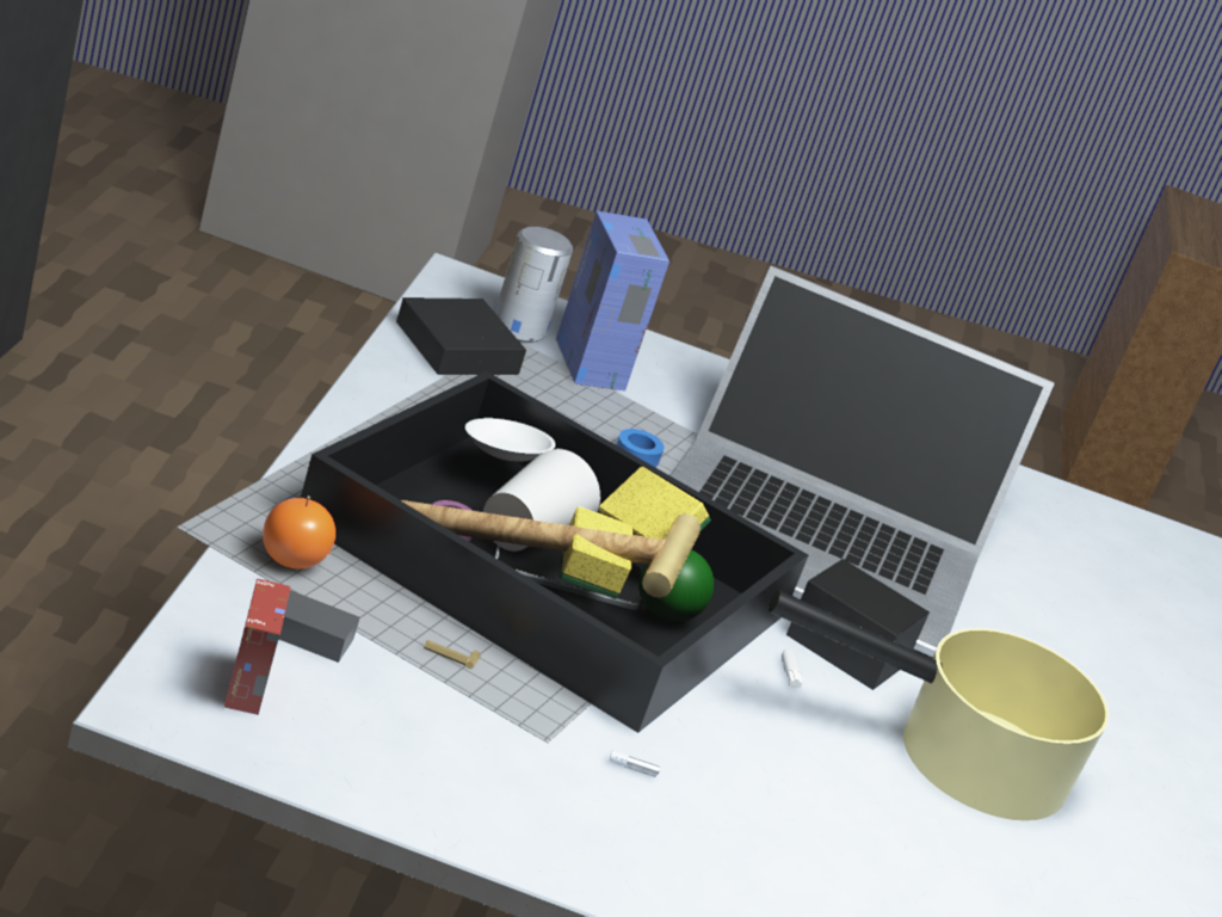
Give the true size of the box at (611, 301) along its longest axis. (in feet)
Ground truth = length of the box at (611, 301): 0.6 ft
It's 0.6 ft, as stated.
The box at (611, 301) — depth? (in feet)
7.3 ft.
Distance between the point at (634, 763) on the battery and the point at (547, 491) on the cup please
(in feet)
I get 1 ft.
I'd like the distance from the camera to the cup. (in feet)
The depth is 6.4 ft.
